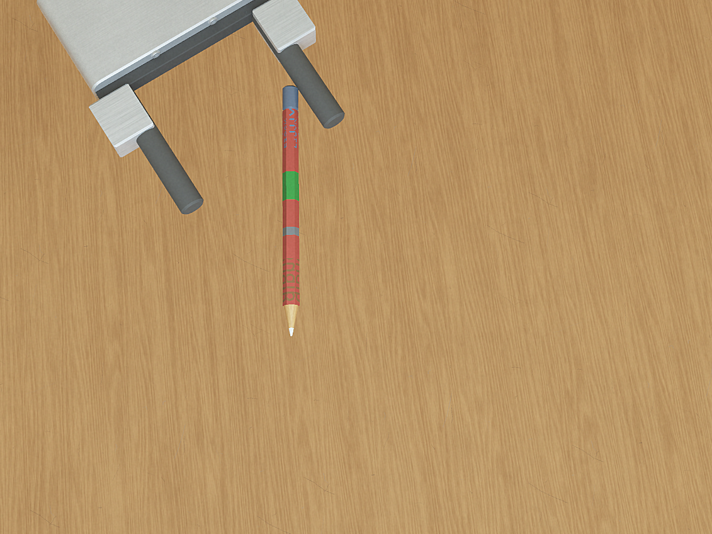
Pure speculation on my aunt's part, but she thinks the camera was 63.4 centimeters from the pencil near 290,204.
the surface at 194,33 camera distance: 56.9 centimeters
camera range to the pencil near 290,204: 55.3 centimeters
